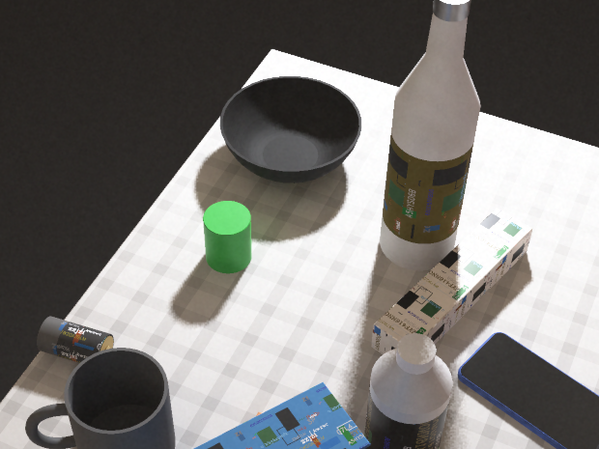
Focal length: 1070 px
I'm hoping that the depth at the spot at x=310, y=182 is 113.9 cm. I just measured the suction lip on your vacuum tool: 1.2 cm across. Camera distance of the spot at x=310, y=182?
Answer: Depth: 114.5 cm.
